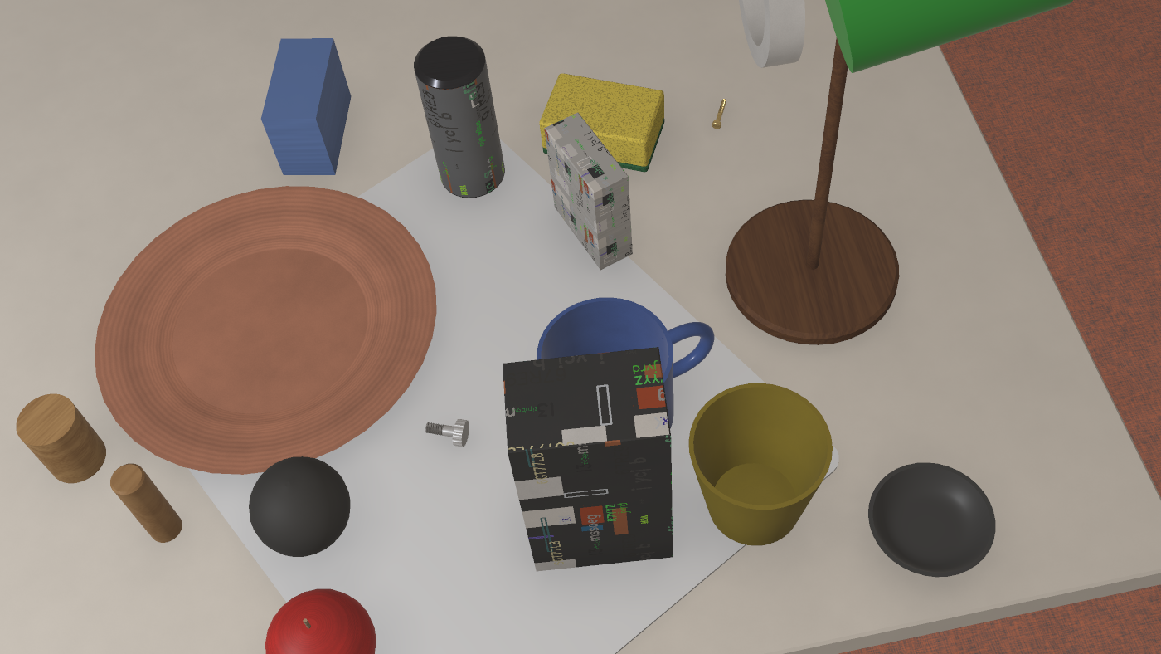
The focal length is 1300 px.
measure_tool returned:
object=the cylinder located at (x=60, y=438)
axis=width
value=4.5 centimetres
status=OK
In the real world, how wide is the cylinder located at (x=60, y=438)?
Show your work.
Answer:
Actual size = 4.5 cm (given)
So the width is 4.5 cm.
